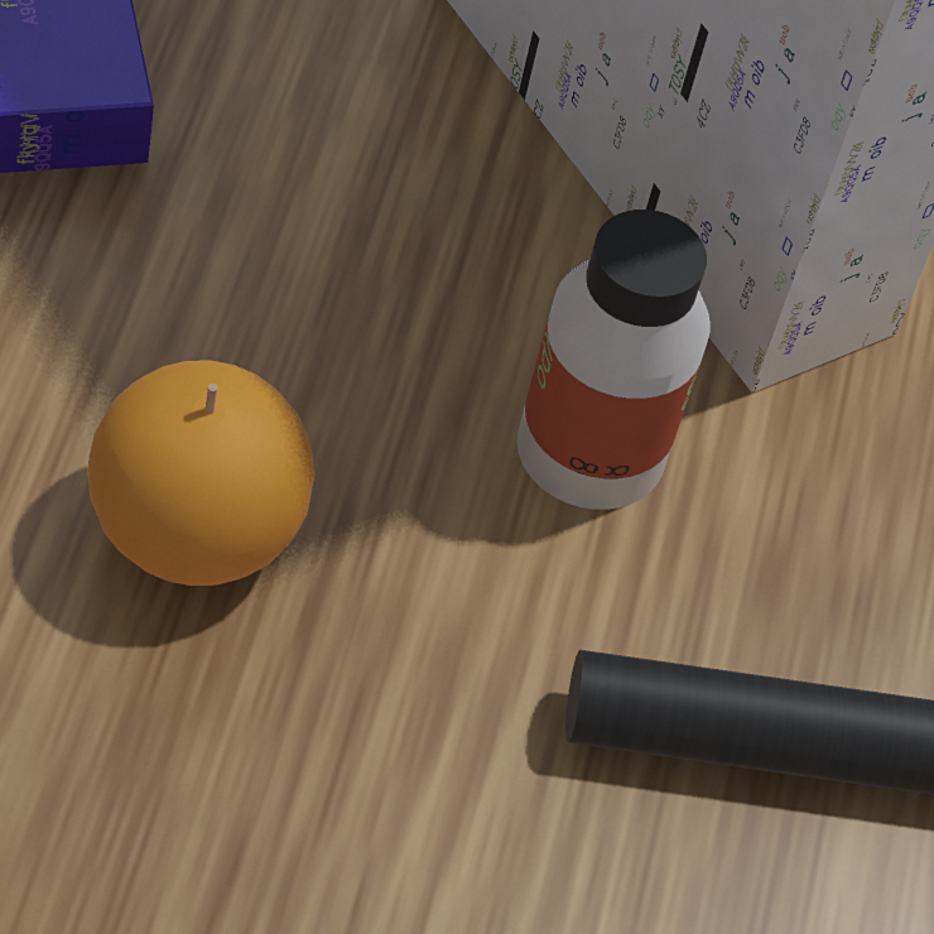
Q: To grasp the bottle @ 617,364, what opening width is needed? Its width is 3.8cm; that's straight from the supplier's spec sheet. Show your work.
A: Actual span ≈ 3.8 cm, as given
There's nothing to calculate: the width is 3.8 cm.
